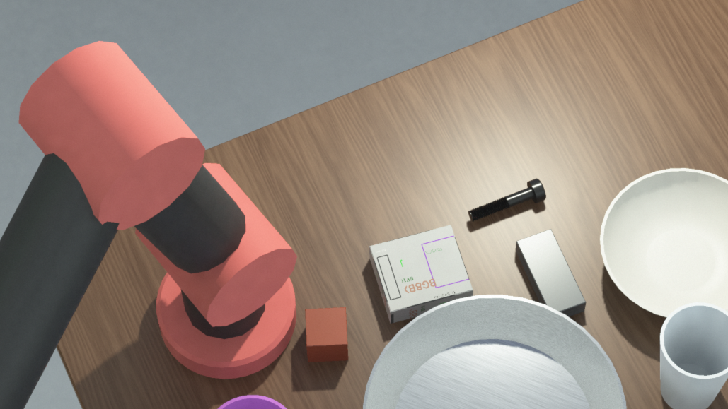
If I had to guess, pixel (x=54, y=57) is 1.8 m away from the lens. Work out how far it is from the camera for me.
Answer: 3.39 m.
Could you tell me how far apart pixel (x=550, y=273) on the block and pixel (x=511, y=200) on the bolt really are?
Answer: 0.09 m.
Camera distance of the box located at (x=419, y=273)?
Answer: 2.17 m.
